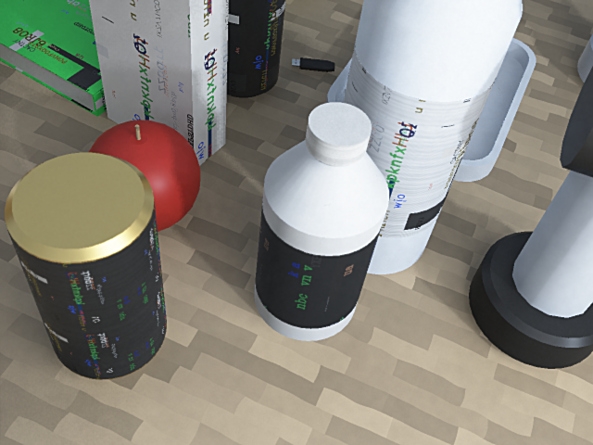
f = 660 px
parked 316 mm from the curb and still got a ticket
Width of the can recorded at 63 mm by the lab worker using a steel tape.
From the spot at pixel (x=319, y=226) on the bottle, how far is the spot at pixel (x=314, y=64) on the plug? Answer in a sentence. I get 279 mm.
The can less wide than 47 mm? Nope
